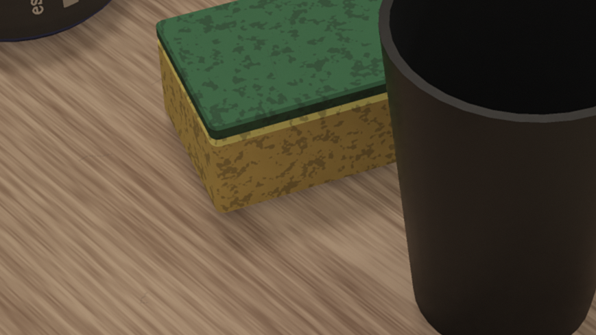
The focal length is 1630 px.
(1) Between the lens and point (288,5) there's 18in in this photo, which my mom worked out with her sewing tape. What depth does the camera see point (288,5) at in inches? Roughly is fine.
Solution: 18in.
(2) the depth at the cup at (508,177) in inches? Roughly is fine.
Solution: 14in.
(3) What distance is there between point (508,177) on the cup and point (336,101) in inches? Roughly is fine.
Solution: 3in.
